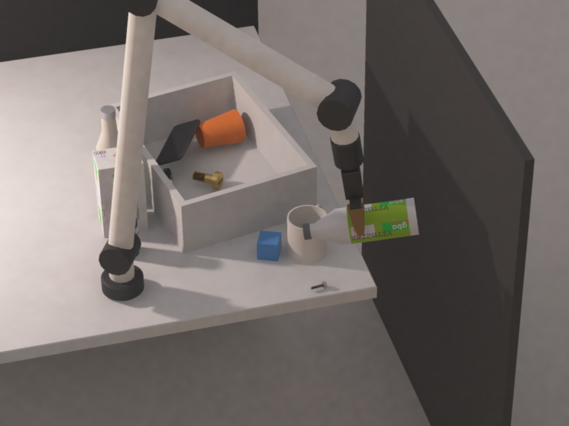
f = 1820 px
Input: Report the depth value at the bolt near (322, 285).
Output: about 3.58 m
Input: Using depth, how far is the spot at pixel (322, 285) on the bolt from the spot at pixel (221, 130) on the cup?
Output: about 0.51 m
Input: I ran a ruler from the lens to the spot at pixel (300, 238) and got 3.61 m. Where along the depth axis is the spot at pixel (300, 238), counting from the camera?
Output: 3.61 m
